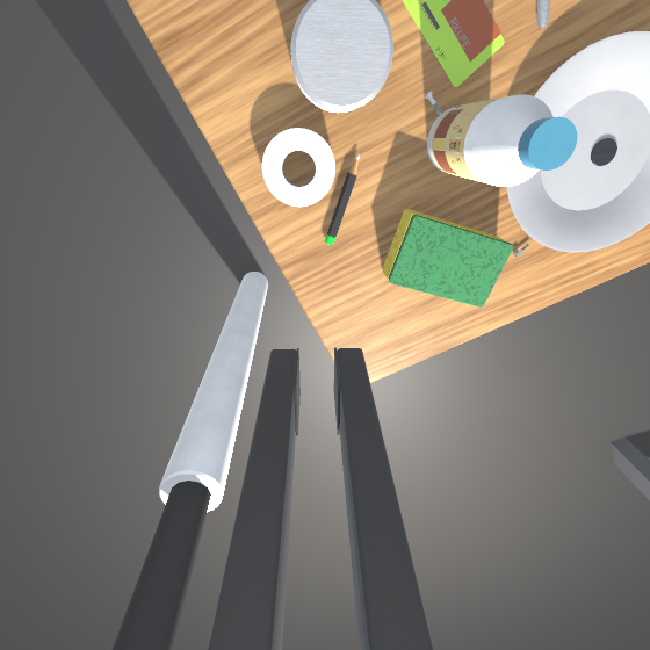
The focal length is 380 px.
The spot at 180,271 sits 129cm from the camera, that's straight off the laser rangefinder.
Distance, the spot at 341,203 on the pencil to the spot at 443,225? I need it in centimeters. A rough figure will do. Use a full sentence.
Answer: From the spot at 341,203 on the pencil to the spot at 443,225 it is 10cm.
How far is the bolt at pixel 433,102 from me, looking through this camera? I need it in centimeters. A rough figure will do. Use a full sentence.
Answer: Along the camera's viewing axis, the bolt at pixel 433,102 is 36cm out.
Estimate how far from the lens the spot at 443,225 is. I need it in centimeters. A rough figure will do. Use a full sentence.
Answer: The distance from the camera to the spot at 443,225 is 38cm.
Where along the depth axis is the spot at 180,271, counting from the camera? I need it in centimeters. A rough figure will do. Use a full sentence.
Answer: The distance between the lens and the spot at 180,271 is 129cm.
